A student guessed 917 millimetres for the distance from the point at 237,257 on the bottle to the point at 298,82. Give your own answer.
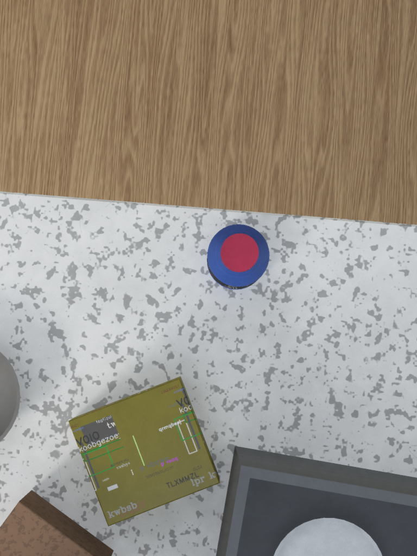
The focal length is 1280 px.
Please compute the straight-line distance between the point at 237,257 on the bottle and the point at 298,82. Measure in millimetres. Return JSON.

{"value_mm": 806}

